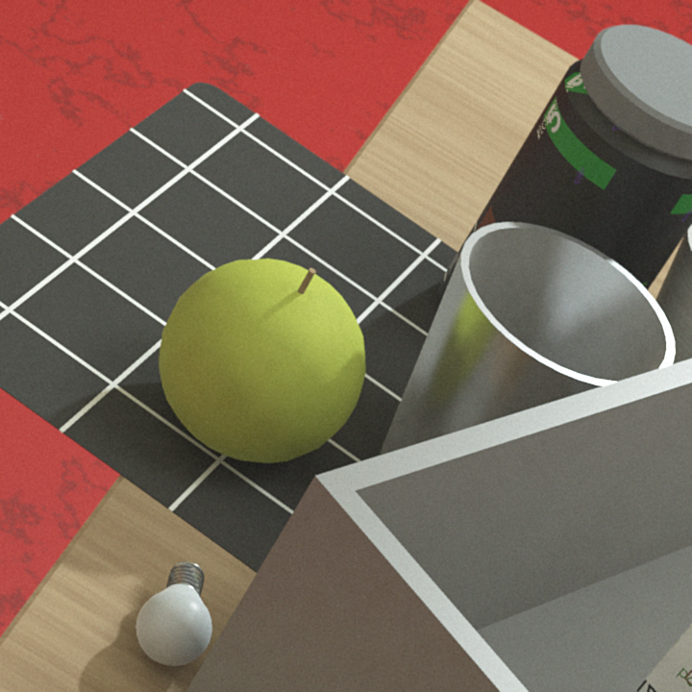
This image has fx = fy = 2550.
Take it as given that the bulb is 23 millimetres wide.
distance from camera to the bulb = 821 millimetres.
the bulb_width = 23 millimetres.
